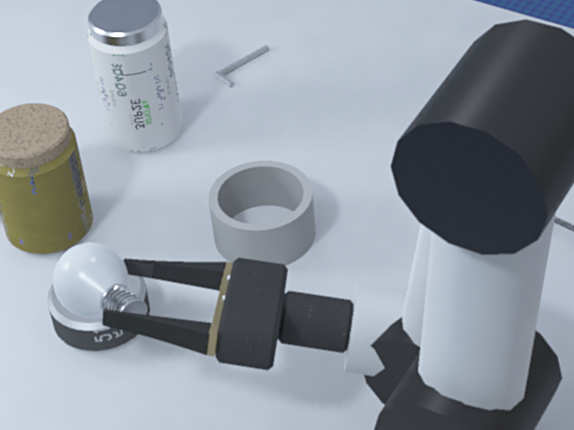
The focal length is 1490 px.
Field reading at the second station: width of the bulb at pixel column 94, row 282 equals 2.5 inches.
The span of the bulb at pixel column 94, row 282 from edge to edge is 2.5 inches.
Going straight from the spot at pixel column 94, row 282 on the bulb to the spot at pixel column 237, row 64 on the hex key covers 20.8 inches.
